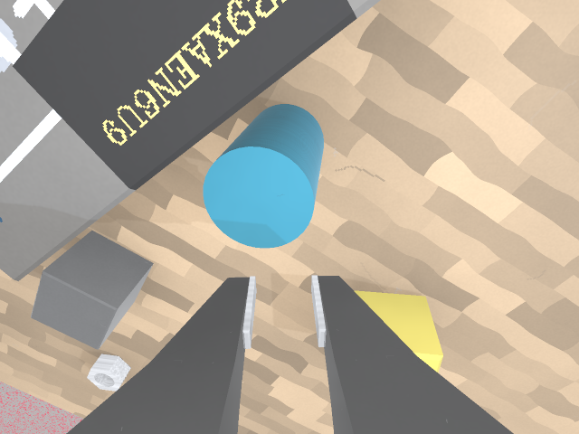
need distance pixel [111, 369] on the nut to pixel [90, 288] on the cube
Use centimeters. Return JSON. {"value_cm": 7.2}
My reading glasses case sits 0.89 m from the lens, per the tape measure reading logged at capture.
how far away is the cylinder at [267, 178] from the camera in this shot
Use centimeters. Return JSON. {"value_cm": 6.8}
